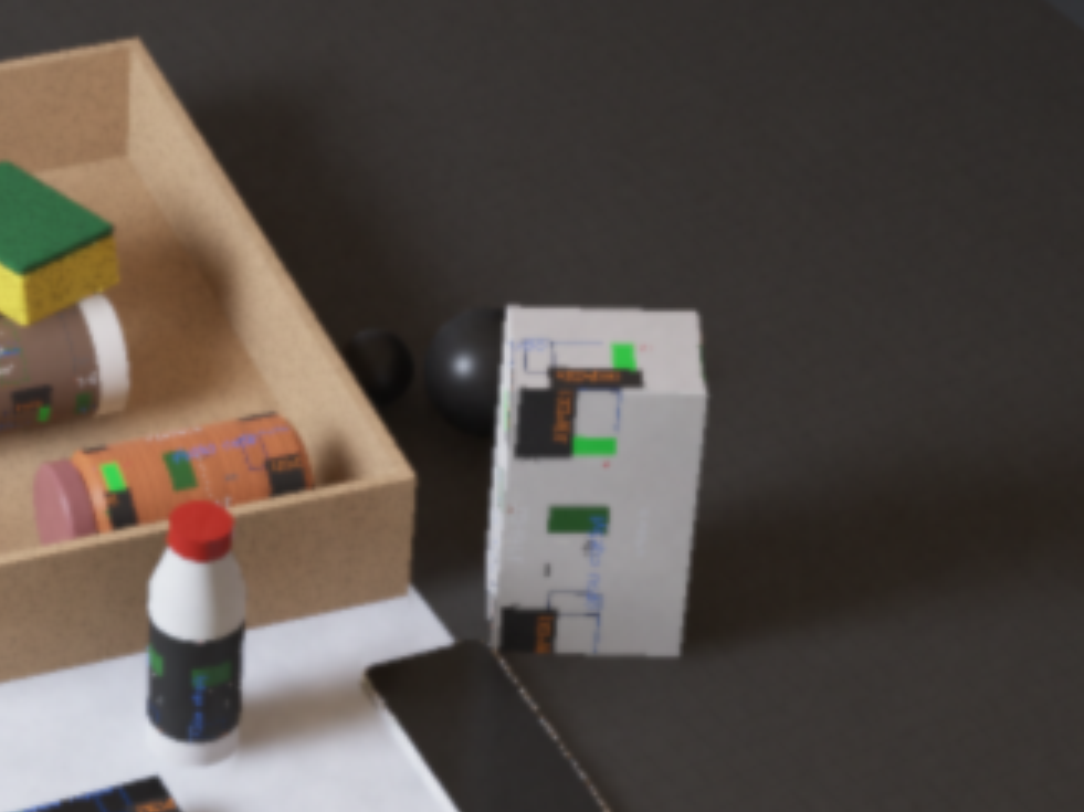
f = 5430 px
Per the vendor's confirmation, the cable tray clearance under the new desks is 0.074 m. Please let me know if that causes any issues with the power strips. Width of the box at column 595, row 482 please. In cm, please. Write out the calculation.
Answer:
Depth ≈ 258.6 cm
Opposite edges: (494, 474), (695, 489)
Size in pixels = √((695 − 494)² + (489 − 474)²) = 202 px
Actual size = depth × size in pixels ÷ focal length = 258.6 × 202 ÷ 5430 = 9.6 cm
